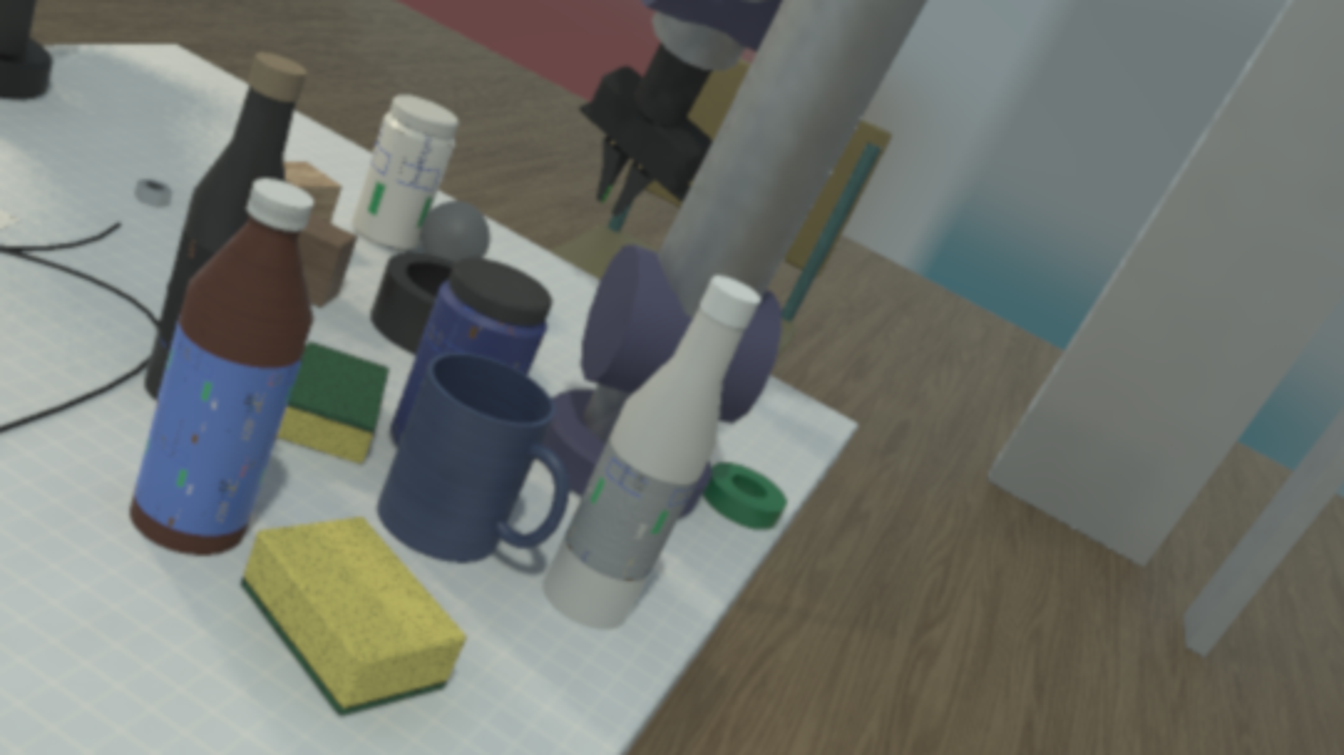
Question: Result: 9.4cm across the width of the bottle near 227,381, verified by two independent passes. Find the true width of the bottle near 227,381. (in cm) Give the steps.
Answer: Physical span = 9.4 cm (given)
Answer: 9.4 cm
